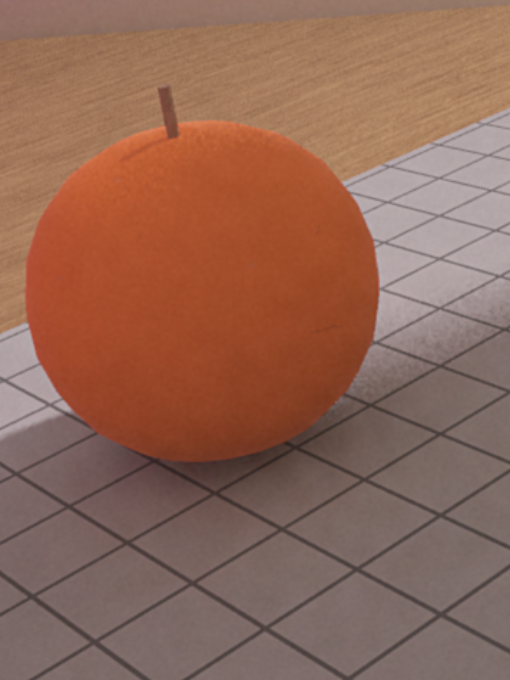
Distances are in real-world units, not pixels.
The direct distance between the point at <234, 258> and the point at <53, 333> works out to 3.9cm.
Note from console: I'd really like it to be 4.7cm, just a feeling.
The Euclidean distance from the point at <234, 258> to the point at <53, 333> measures 3.9cm.
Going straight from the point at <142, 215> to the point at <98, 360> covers 2.8cm.
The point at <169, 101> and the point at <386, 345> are 8.6cm apart.
